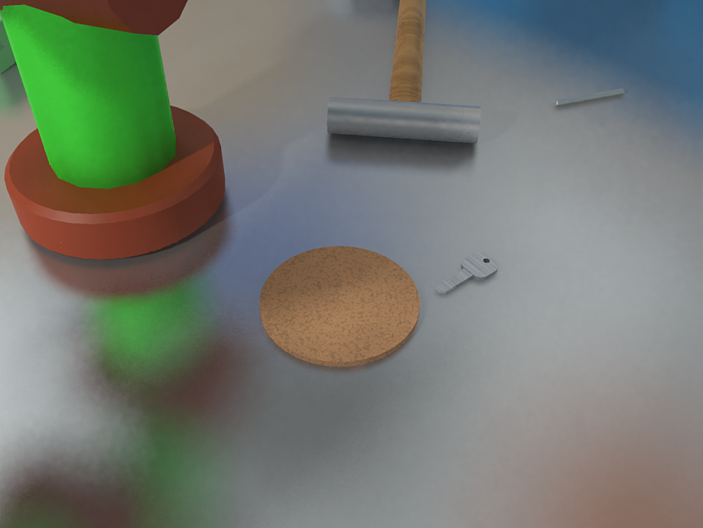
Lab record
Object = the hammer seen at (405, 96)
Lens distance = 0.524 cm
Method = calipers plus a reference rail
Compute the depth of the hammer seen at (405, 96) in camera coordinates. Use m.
0.524 cm can't be right. It looks like about 0.524 meters.
